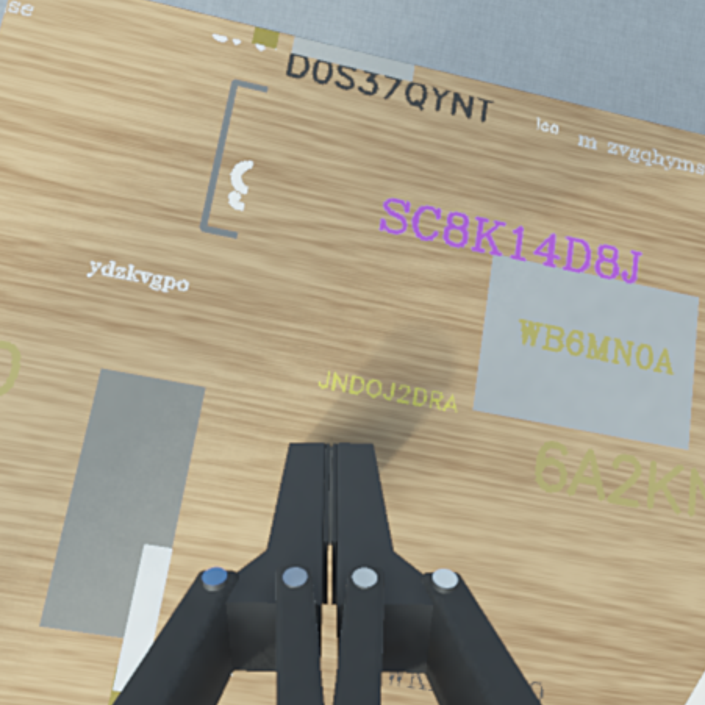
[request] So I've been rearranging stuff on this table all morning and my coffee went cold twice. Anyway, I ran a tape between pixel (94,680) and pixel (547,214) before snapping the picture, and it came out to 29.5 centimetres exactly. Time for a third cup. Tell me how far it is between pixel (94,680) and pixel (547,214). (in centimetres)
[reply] 29.5 centimetres
